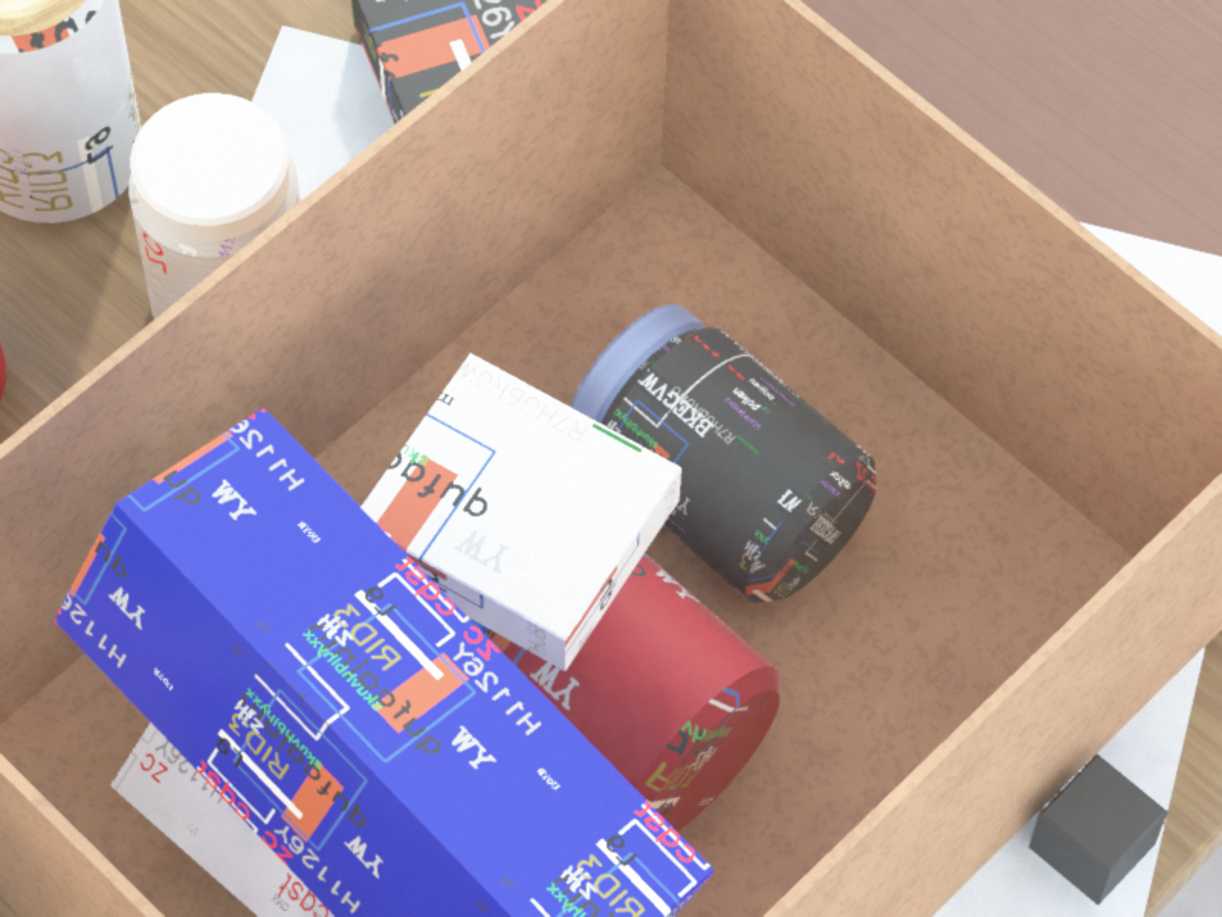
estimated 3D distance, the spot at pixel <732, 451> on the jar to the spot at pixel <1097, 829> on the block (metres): 0.2
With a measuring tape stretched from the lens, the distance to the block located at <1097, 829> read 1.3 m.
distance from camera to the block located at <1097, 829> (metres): 1.3
